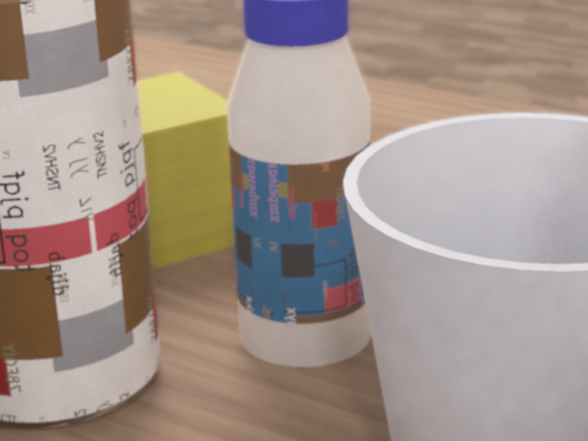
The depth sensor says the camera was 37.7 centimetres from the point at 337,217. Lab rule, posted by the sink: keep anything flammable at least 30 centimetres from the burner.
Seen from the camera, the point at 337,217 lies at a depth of 37.7 centimetres.
